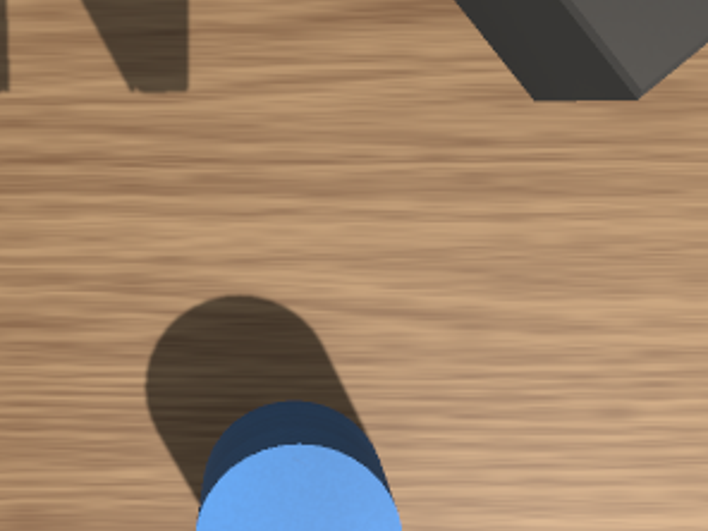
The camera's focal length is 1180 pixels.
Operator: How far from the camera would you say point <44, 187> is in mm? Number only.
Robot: 188
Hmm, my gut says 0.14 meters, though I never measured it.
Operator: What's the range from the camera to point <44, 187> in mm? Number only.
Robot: 188
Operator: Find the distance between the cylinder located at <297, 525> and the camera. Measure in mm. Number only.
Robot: 172
